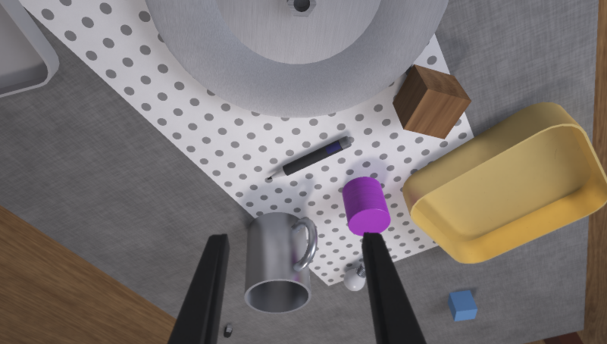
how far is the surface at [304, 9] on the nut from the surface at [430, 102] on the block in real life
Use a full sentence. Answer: A string stretched from the surface at [430, 102] on the block to the surface at [304, 9] on the nut would measure 12.7 centimeters.
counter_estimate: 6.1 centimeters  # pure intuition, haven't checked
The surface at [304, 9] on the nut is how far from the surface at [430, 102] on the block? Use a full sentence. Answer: A straight line from the surface at [430, 102] on the block to the surface at [304, 9] on the nut would be 12.7 centimeters long.
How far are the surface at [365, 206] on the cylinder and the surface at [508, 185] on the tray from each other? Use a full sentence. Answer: From the surface at [365, 206] on the cylinder to the surface at [508, 185] on the tray it is 18.3 centimeters.
